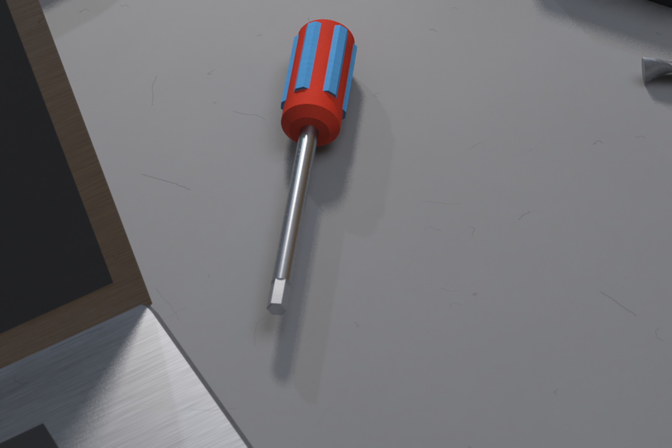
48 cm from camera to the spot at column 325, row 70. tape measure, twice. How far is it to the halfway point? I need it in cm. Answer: 24 cm
